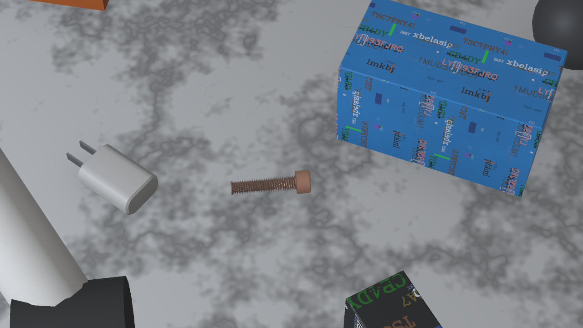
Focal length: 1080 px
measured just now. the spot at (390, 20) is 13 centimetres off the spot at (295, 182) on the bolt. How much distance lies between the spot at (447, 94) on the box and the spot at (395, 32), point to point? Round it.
approx. 6 centimetres
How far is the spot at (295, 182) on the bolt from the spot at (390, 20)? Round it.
13 centimetres
